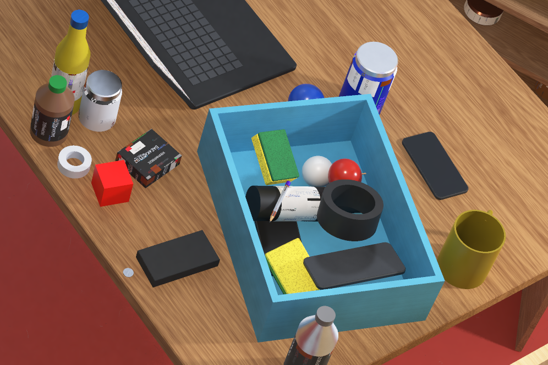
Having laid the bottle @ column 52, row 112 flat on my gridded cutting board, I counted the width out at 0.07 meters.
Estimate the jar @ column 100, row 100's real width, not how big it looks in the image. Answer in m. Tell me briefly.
0.07 meters
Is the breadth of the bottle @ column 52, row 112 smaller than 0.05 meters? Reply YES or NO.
NO
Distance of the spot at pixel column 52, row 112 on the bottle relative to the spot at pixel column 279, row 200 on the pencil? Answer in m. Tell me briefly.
Straight line: 0.44 meters.
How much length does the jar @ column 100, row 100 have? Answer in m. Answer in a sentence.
It's 0.12 meters long.
